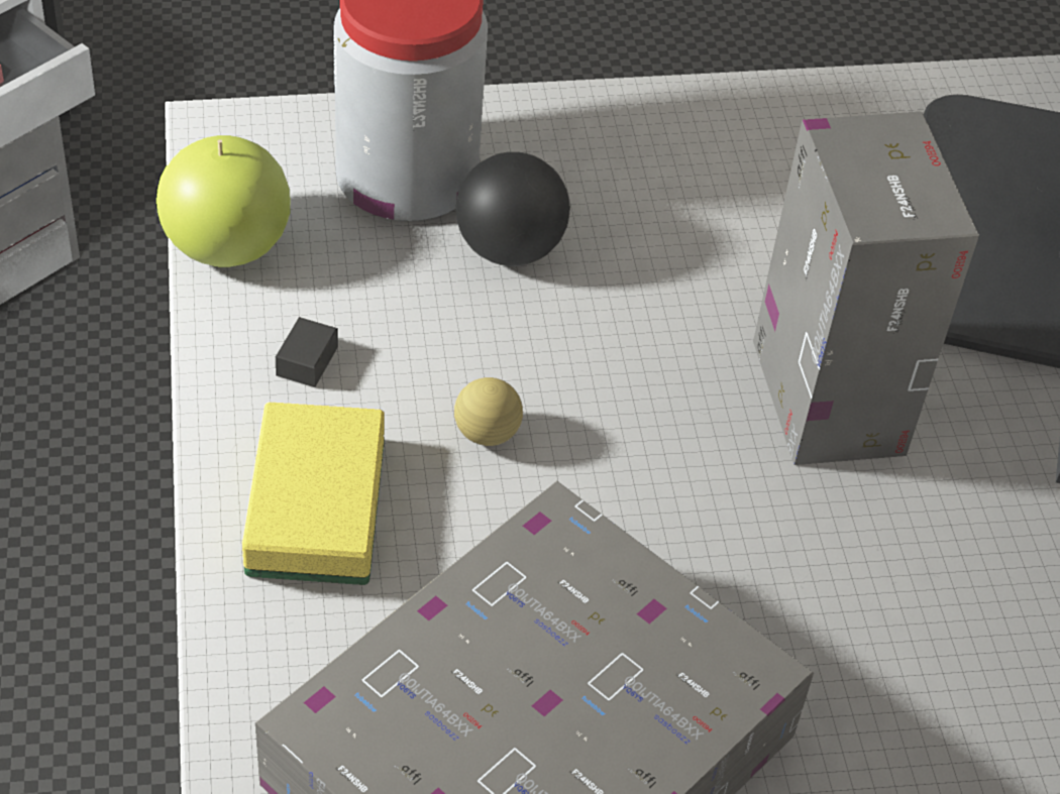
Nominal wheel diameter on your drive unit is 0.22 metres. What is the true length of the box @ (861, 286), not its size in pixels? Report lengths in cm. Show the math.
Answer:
Depth: about 101.1 cm
Edges: (827, 461), (905, 112)
Apparent size = sqrt((905 - 827)^2 + (461 - 112)^2) = 358 px
Focal length: about 1940 px
True size = depth * apparent size / focal length = 101.1 * 358 / 1940 = 18.7 cm
